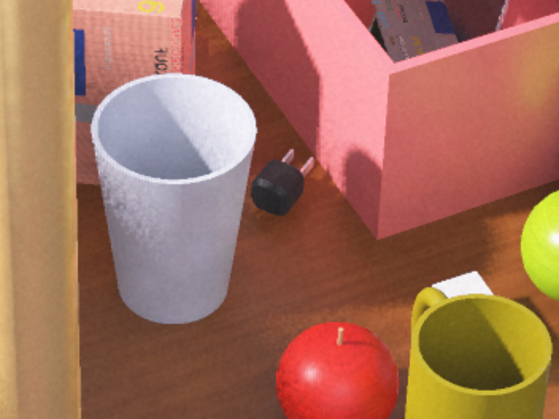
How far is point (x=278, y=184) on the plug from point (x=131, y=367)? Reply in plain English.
Measured point to point, point (x=278, y=184) on the plug and point (x=131, y=367) are 0.14 meters apart.

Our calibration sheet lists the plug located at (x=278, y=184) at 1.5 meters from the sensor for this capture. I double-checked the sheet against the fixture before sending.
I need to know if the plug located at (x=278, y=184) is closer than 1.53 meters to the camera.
yep

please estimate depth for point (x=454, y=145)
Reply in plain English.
In camera coordinates, point (x=454, y=145) has a depth of 1.48 meters.

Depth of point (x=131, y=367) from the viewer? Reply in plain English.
The camera is separated from point (x=131, y=367) by 1.43 meters.

